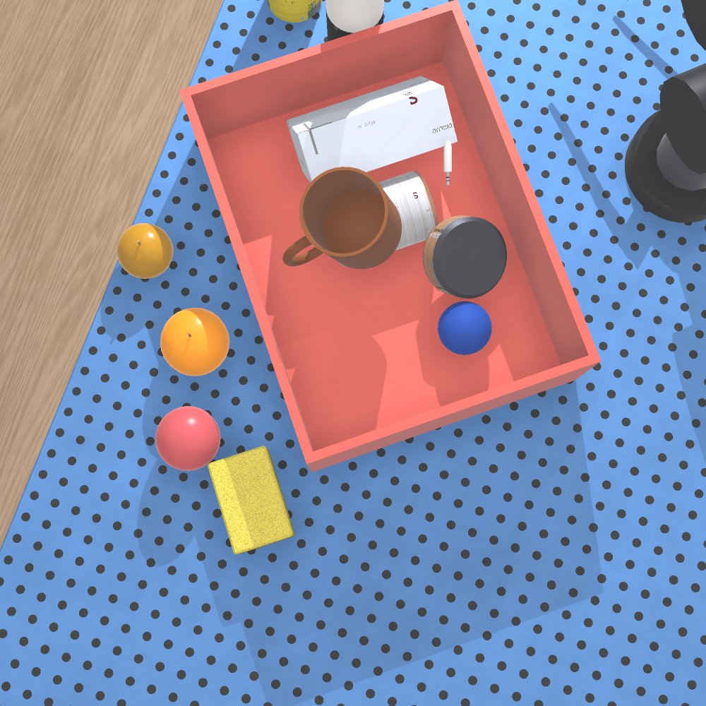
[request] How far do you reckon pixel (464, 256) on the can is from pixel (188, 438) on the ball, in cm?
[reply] 33.8 cm
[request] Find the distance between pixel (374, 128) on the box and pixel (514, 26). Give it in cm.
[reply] roughly 25.6 cm
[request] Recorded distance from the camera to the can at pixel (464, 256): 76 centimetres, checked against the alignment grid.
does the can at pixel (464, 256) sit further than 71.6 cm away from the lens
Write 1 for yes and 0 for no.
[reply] 1
